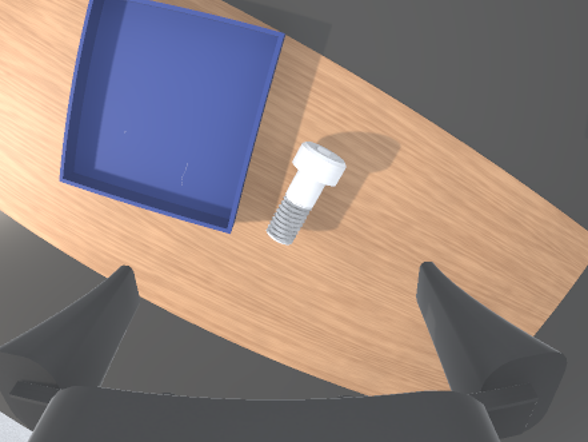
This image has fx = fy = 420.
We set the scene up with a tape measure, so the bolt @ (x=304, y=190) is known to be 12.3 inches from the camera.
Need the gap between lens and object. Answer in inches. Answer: 12.3 inches
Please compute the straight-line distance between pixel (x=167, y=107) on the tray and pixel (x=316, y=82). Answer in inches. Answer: 4.7 inches
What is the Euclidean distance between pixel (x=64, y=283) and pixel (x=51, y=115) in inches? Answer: 6.7 inches
